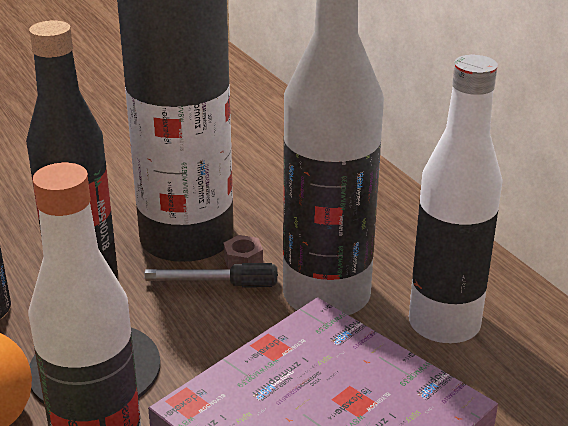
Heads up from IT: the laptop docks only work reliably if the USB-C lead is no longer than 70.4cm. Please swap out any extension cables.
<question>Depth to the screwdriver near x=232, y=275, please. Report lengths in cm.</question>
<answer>82.5</answer>
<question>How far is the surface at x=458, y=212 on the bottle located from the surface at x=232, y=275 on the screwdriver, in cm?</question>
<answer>21.6</answer>
